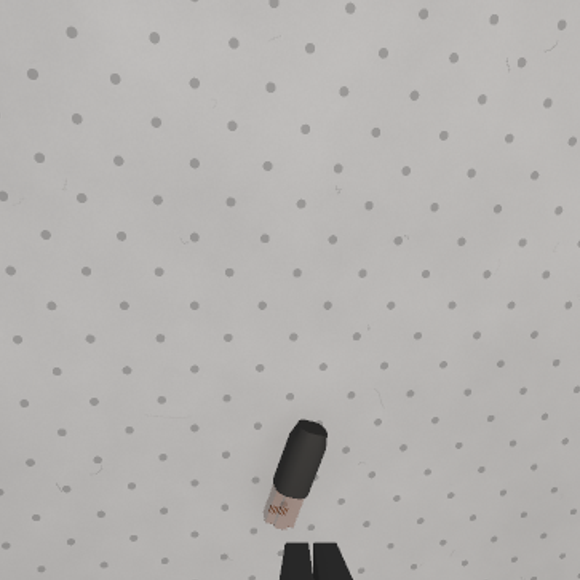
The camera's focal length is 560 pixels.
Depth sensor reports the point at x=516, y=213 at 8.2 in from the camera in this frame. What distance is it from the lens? 8.2 in
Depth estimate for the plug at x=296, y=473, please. 8 in
